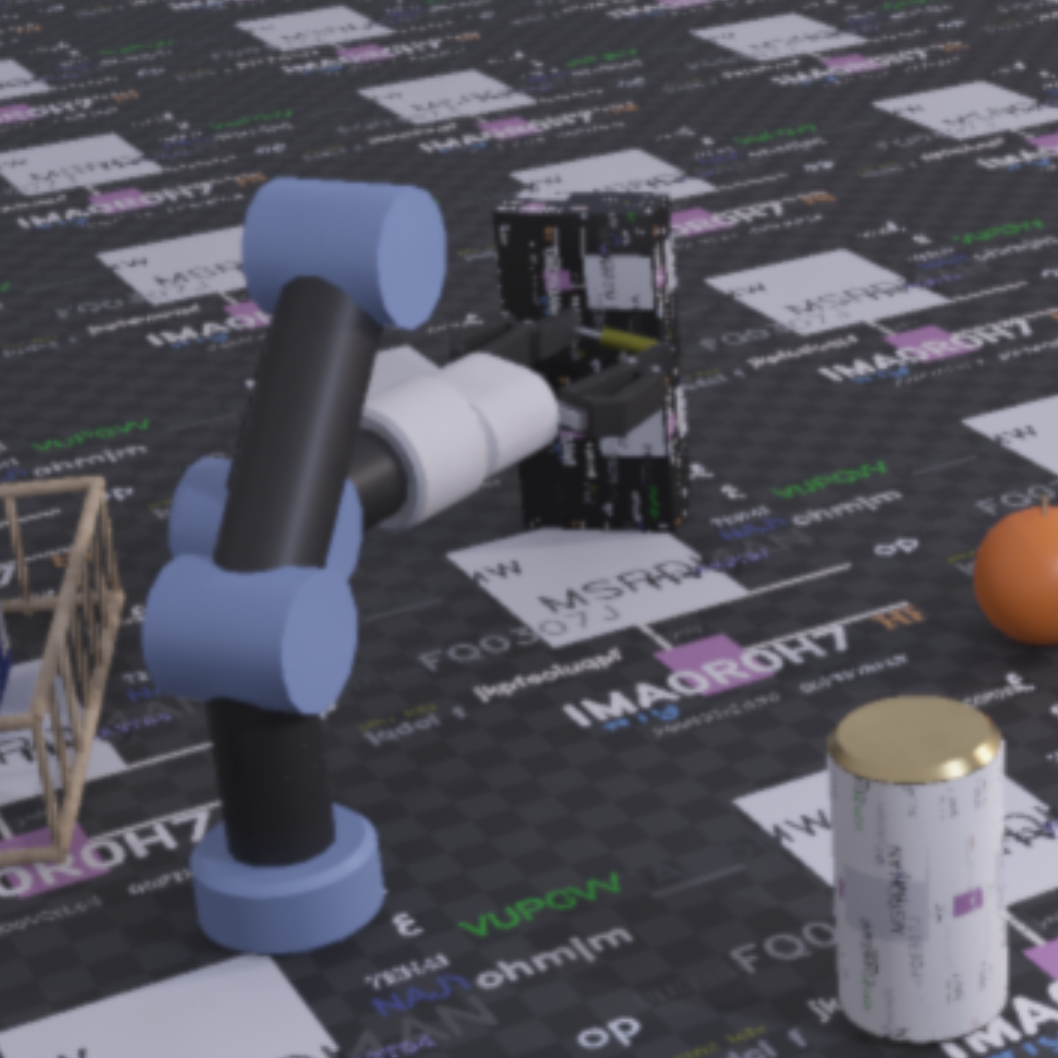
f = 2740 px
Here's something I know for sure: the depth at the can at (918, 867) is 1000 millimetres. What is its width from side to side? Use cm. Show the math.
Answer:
Distance from the camera = 100.0 cm (given)
Endpoints: (833, 872), (1001, 868)
Apparent span = √((1001 - 833)² + (872 - 868)²) = 168 px
Real span = distance from the camera · apparent span / focal length = 100.0 · 168 / 2740 = 6.1 cm
